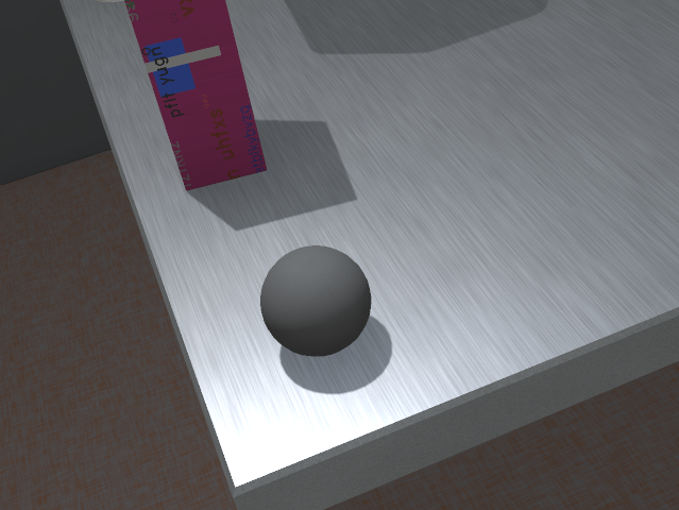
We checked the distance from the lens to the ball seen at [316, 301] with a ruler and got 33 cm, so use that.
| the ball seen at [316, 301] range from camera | 33 cm |
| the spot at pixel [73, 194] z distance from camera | 203.4 cm |
